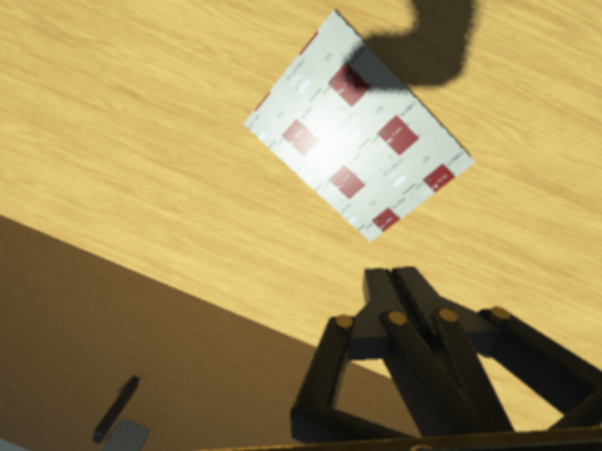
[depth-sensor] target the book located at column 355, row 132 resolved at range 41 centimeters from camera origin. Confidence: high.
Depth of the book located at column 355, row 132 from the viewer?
41 centimeters.

